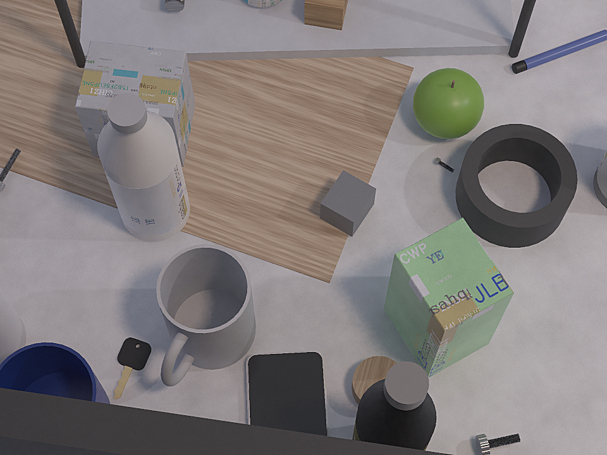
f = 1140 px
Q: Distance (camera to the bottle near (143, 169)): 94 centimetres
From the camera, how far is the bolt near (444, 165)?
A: 109.7 centimetres
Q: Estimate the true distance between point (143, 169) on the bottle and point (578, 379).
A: 42.5 centimetres
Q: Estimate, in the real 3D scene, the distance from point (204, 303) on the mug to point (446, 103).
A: 29 centimetres
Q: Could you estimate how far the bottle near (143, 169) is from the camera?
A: 94 centimetres
